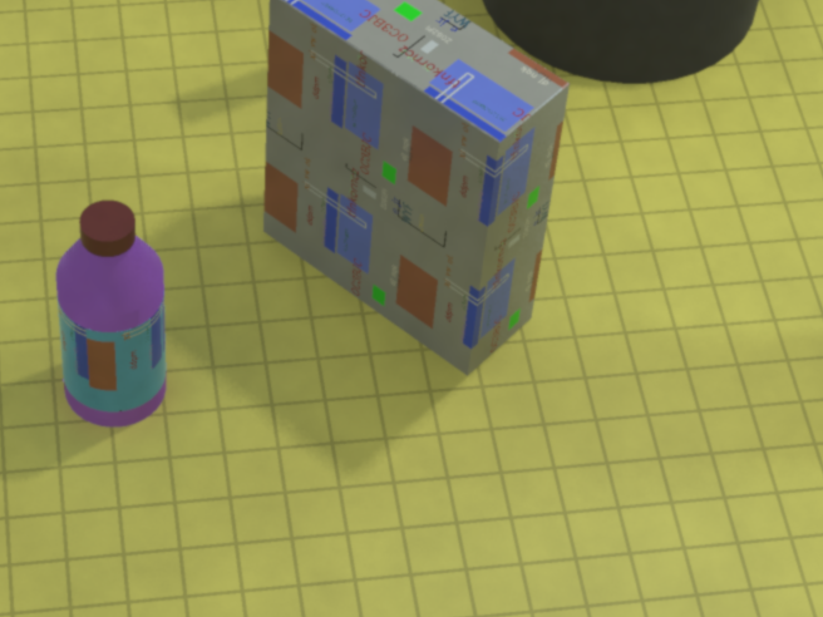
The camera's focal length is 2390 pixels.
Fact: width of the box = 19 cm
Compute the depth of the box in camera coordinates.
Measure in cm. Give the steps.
Physical size = 19.0 cm (given)
Opposite edges: (268, 71), (542, 245)
Size in the image = √((542 - 268)² + (245 - 71)²) = 325 px
Distance from the camera = focal length × physical size / size in the image = 2390 × 19.0 / 325 = 139.7 cm
